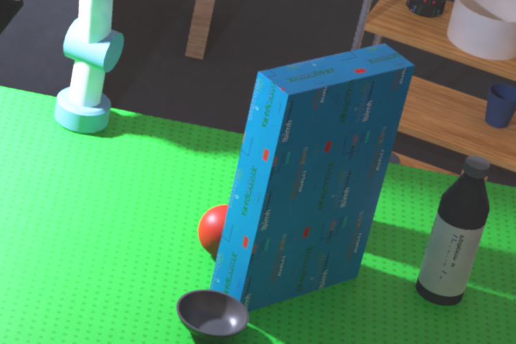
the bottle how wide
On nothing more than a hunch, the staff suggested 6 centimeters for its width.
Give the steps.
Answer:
Depth ≈ 228.9 cm
Endpoints: (433, 223), (480, 237)
Apparent size = √((480 - 433)² + (237 - 223)²) = 49 px
Focal length ≈ 1880 px
True size = depth × apparent size / focal length = 228.9 × 49 / 1880 = 6.0 cm
